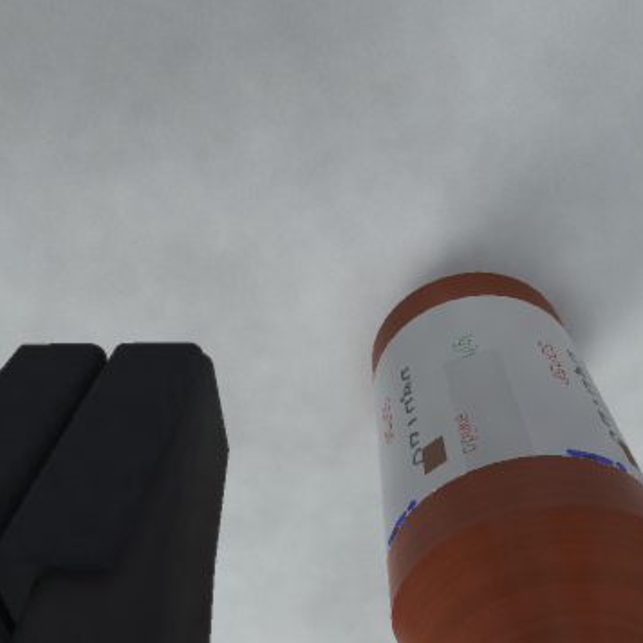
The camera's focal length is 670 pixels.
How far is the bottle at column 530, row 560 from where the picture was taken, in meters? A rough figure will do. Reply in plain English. 0.12 metres.
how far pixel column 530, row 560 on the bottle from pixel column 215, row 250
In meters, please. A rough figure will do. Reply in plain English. Looks like 0.13 metres.
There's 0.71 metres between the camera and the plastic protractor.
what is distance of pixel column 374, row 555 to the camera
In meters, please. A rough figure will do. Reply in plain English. Close to 0.28 metres.
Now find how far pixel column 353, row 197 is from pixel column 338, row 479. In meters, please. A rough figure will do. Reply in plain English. Somewhere around 0.11 metres.
